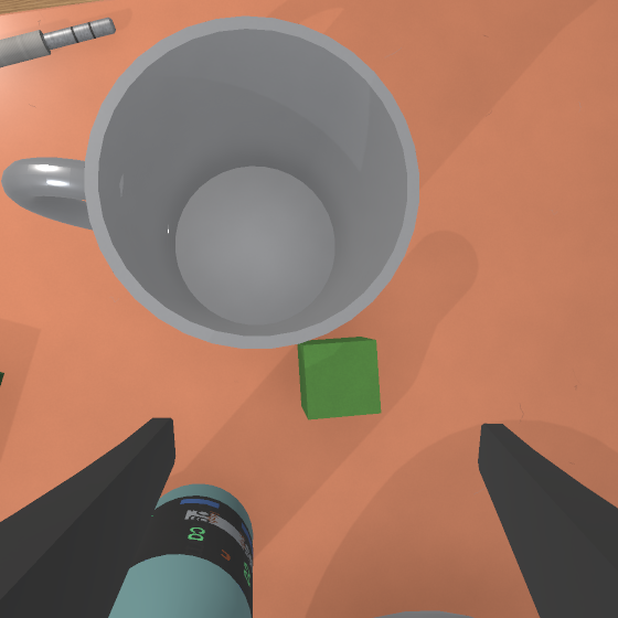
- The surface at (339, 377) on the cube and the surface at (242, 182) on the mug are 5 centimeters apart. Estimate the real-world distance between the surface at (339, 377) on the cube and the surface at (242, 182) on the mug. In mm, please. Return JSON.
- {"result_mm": 50}
